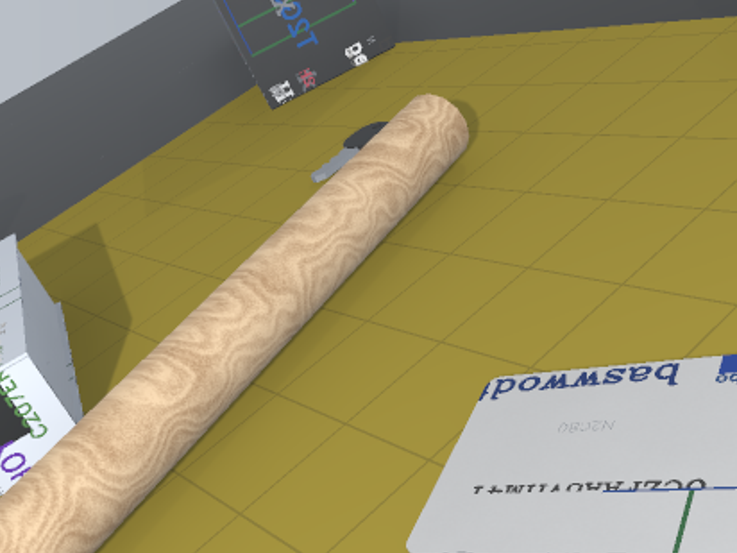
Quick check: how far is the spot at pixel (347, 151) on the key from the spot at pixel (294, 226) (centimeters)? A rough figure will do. From the spot at pixel (347, 151) on the key to the spot at pixel (294, 226) it is 11 cm.
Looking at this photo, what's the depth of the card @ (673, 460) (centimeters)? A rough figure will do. Relative to the camera, the card @ (673, 460) sits at a depth of 20 cm.
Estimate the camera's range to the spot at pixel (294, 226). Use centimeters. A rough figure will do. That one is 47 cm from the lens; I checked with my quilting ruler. The depth at the spot at pixel (294, 226) is 47 cm.
